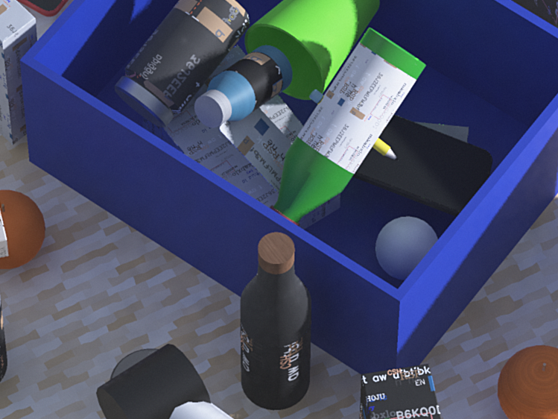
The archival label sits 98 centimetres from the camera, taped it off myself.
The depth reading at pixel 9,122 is 374 centimetres.
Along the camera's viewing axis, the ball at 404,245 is 366 centimetres out.
